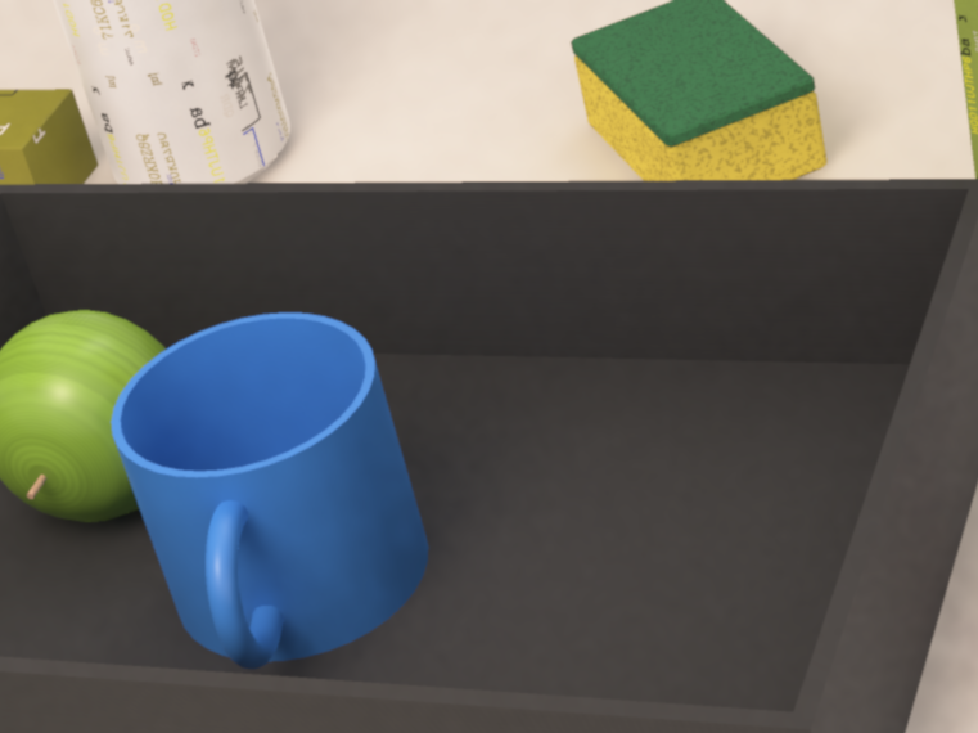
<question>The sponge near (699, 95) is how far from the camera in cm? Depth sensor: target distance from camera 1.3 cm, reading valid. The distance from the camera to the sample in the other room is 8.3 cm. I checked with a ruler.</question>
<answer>1.3 cm can't be right. It looks like about 103.5 cm.</answer>
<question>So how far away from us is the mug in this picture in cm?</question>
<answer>Approx. 84.4 cm</answer>
